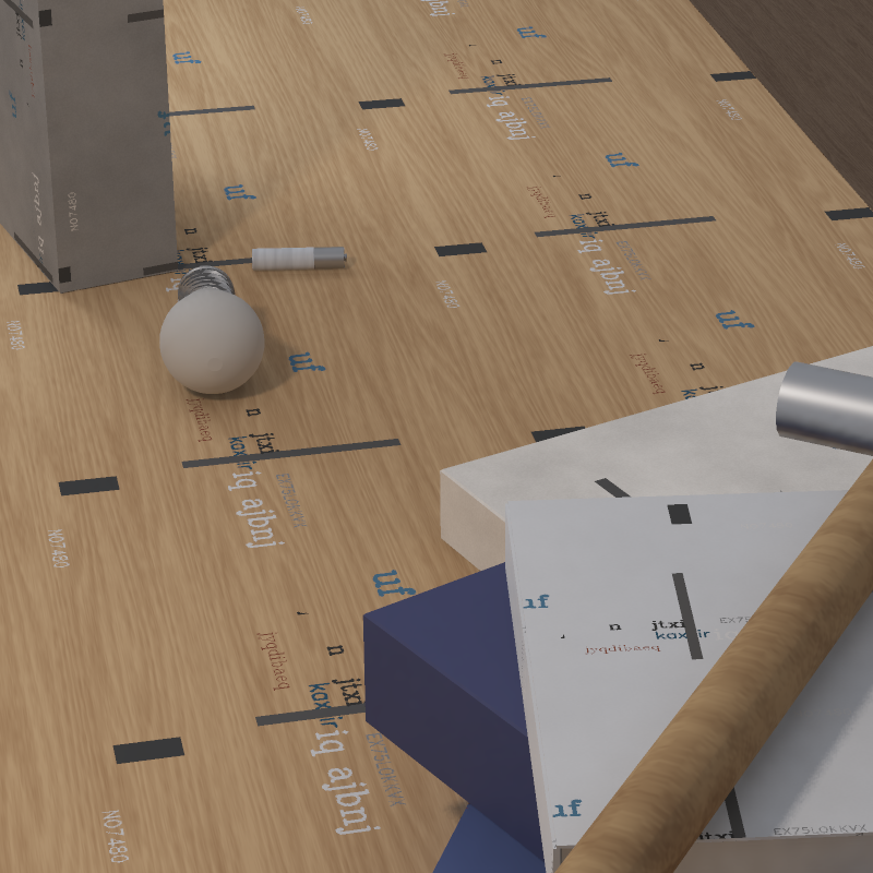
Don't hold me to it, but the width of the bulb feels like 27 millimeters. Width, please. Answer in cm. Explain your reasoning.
Depth ≈ 126.1 cm
Edges: (165, 364), (247, 304)
Span in pixels = sqrt((247 - 165)^2 + (364 - 304)^2) = 102 px
Focal length ≈ 2910 px
Real span = depth * span in pixels / focal length = 126.1 * 102 / 2910 = 4.4 cm
